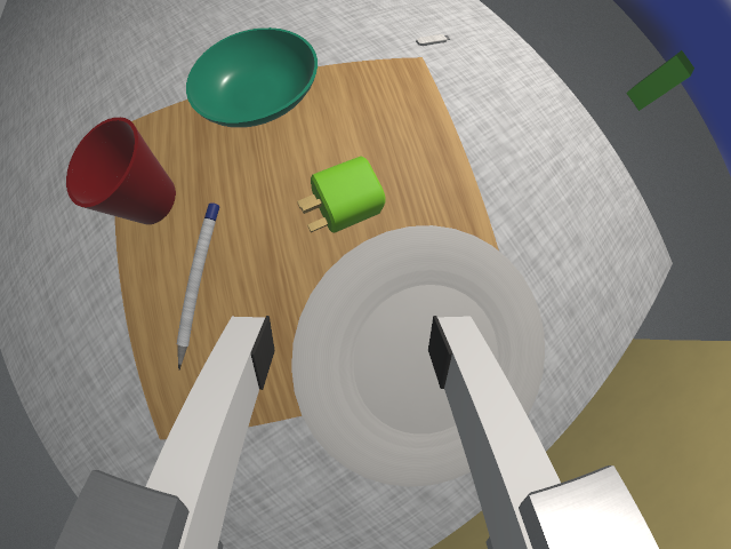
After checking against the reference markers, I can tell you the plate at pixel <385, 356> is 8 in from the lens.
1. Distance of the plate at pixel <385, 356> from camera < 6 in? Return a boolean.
false
